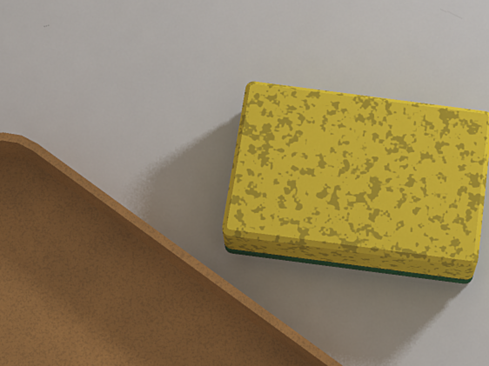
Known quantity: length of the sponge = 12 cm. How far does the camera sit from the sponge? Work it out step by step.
Actual size = 12.0 cm (as stated)
Opposite edges: (232, 166), (483, 198)
Size in the image = sqrt((483 - 232)^2 + (198 - 166)^2) = 253 px
Focal length: about 1760 px
Distance = focal length * actual size / size in the image = 1760 * 12.0 / 253 = 83.5 cm
